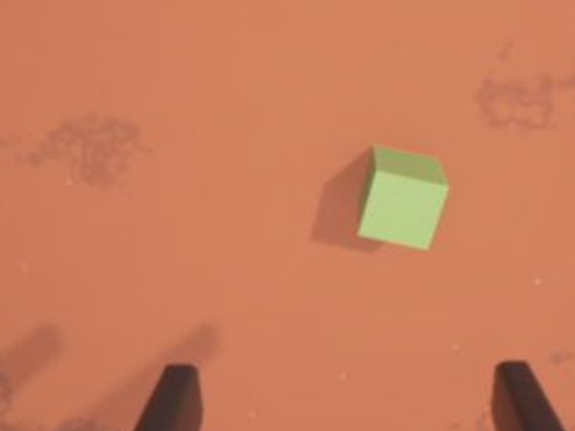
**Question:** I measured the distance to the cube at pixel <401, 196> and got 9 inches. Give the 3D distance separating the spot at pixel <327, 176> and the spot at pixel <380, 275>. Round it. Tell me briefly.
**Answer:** I get 2 inches.

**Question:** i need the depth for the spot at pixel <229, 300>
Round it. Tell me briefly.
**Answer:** The depth is 12 inches.

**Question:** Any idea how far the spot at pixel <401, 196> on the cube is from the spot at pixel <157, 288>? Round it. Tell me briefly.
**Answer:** I get 5 inches.

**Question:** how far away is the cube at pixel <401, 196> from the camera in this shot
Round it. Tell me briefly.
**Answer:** The stated value is 9 inches.

